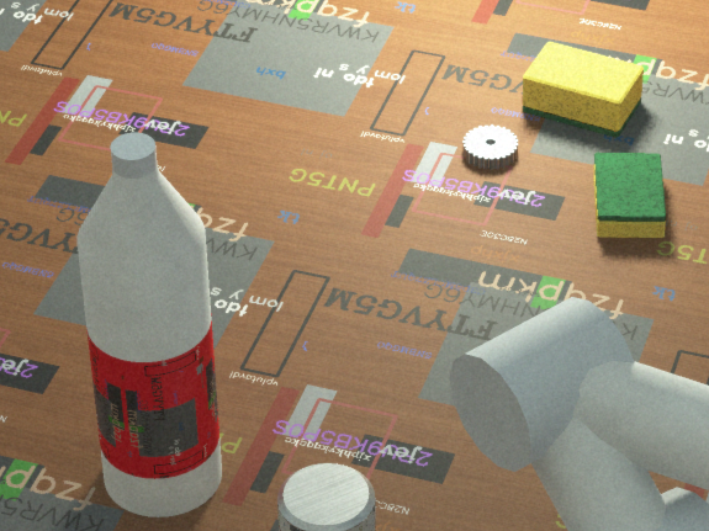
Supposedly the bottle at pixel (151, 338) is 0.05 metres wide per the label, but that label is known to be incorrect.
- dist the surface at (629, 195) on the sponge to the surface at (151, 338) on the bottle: 0.52 metres
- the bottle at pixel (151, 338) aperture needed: 0.09 metres
